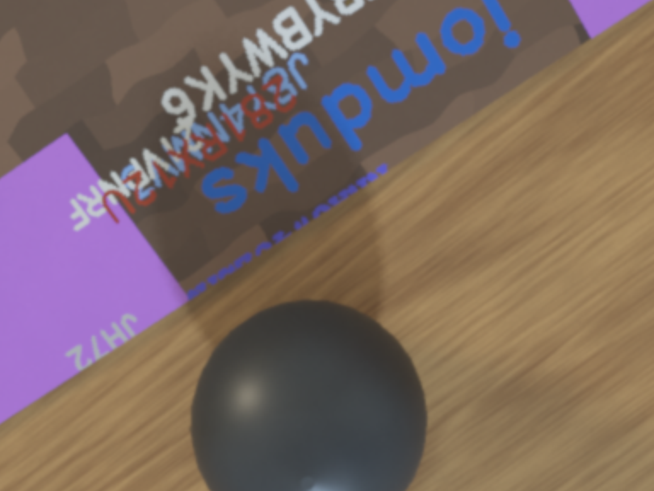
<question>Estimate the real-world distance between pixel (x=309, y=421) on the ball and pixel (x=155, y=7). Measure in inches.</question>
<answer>4.3</answer>
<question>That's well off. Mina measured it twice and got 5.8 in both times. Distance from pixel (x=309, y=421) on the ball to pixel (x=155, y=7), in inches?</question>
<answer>5.8</answer>
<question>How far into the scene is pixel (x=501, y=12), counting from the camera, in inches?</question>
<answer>10.1</answer>
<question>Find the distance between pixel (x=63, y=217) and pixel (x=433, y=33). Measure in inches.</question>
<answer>5.8</answer>
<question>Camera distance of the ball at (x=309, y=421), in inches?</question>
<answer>8.5</answer>
